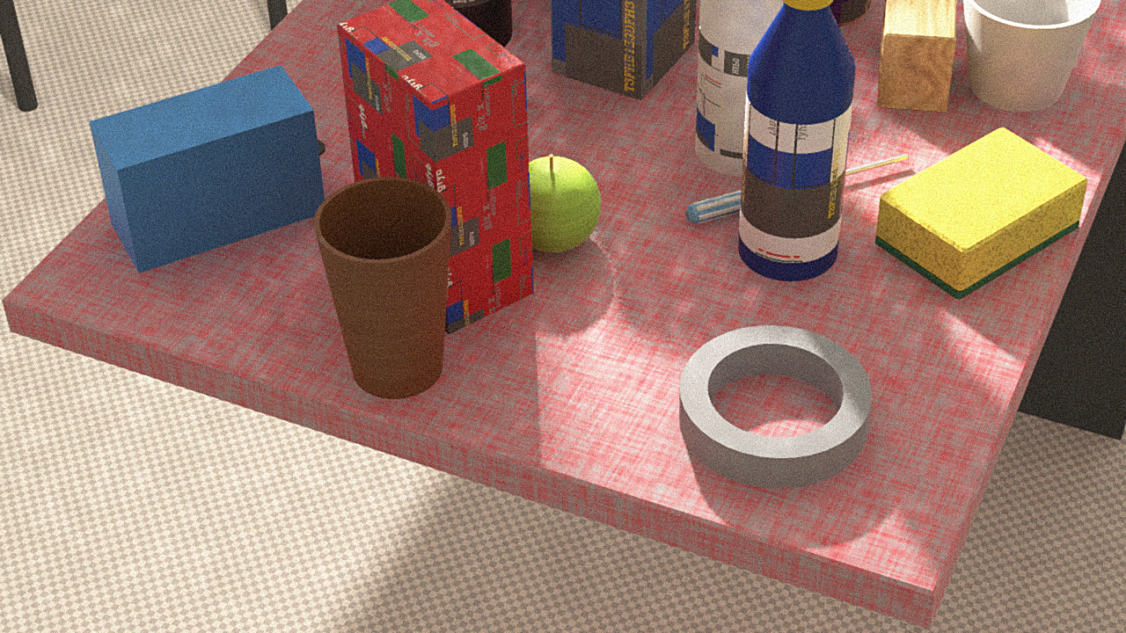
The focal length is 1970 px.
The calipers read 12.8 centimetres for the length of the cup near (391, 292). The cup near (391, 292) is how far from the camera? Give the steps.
Real size ≈ 12.8 cm (your figure)
Endpoints: (382, 177), (382, 397)
Size in pixels = 397 - 177 = 220 px
Depth = focal length × real size / size in pixels = 1970 × 12.8 / 220 = 114.6 cm
